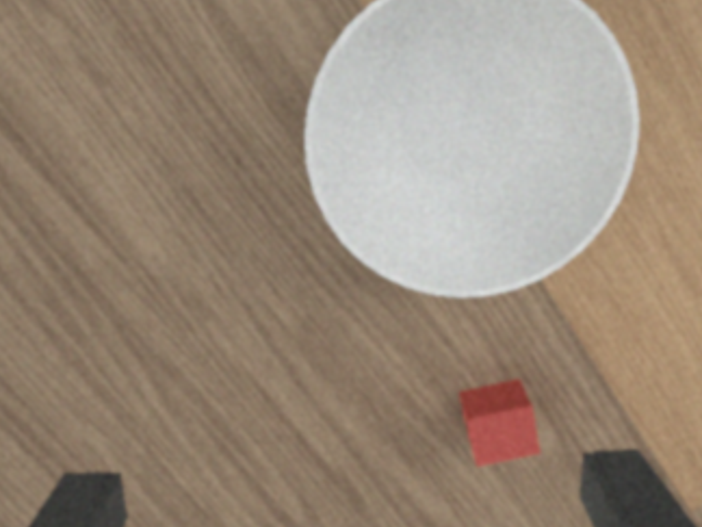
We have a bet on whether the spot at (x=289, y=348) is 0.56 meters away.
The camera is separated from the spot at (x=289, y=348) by 0.5 meters.
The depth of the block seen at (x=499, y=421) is 0.48 meters.
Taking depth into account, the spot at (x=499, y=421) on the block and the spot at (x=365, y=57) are 0.24 meters apart.
